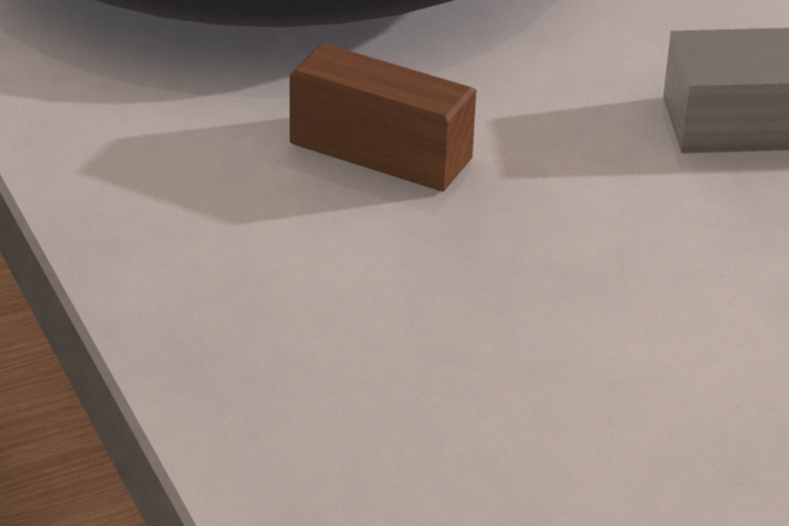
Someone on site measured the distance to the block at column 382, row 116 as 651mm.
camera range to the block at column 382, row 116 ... 651mm
